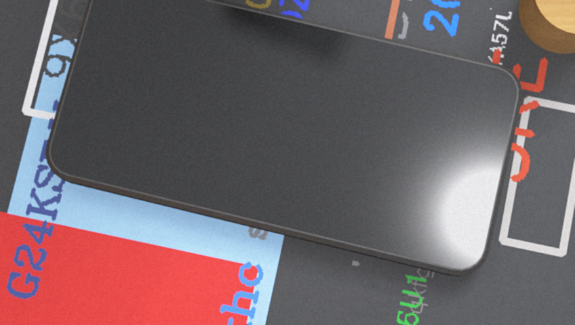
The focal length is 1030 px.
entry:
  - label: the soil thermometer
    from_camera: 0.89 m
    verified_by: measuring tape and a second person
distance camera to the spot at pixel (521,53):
0.336 m
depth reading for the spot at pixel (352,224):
0.319 m
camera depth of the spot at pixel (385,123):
0.324 m
